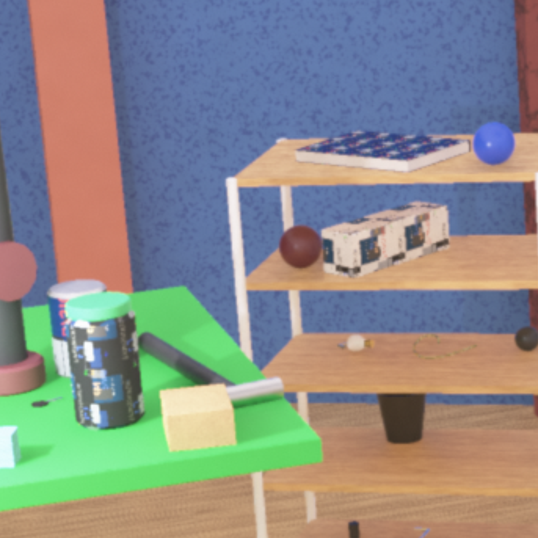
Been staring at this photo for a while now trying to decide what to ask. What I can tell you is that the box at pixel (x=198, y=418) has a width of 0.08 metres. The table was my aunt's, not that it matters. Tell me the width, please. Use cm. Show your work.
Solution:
True span ≈ 8.0 cm (from the question)
No estimate is needed, so the answer is 8.0 cm.
